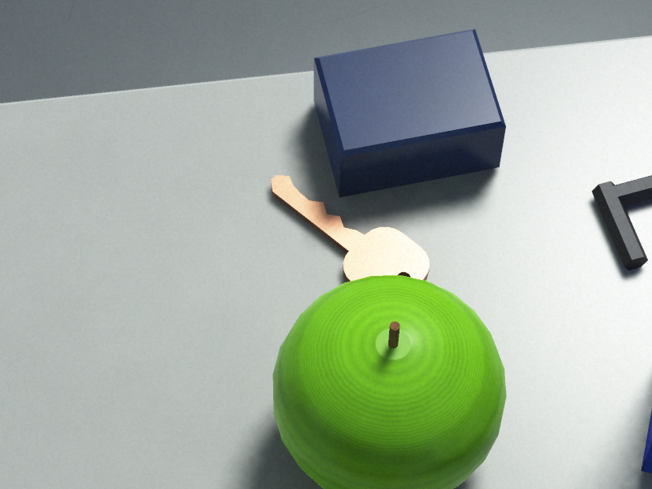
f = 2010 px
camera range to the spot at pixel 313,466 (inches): 20
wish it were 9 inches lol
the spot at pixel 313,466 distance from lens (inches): 20
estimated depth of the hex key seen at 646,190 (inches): 23
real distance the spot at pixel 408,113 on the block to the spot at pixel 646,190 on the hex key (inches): 3
